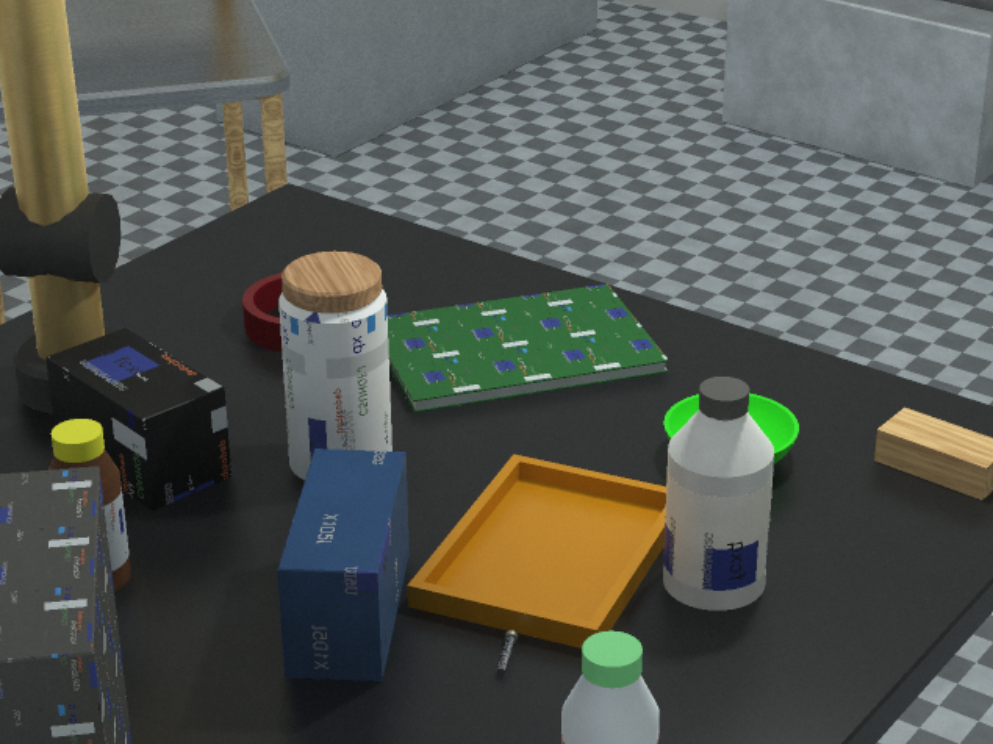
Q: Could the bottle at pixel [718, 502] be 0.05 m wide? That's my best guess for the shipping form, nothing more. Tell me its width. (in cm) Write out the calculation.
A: Distance ≈ 128.1 cm
Edge pixels: (667, 490), (770, 496)
Apparent size = √((770 - 667)² + (496 - 490)²) = 103 px
Focal length ≈ 2110 px
True size = distance × apparent size / focal length = 128.1 × 103 / 2110 = 6.3 cm
